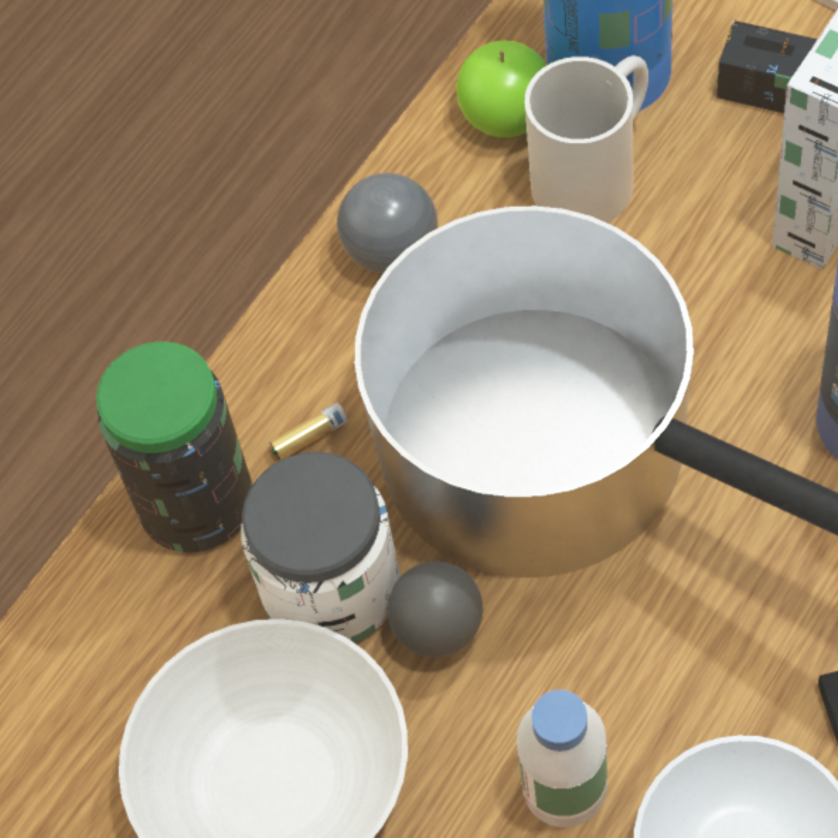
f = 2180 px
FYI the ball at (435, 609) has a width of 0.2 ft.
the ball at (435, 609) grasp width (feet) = 0.2
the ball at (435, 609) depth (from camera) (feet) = 4.7
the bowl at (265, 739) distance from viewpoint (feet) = 4.7
